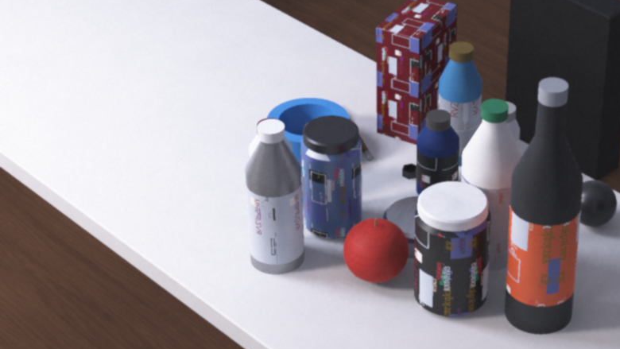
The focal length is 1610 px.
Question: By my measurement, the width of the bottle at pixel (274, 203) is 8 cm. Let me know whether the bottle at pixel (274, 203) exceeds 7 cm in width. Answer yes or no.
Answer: yes

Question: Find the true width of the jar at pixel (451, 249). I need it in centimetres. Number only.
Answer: 10

